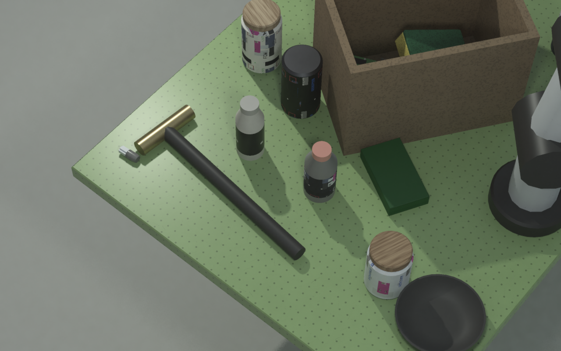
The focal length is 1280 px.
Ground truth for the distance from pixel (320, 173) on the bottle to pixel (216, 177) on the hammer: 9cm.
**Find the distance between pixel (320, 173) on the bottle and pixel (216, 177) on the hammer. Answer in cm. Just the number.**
9

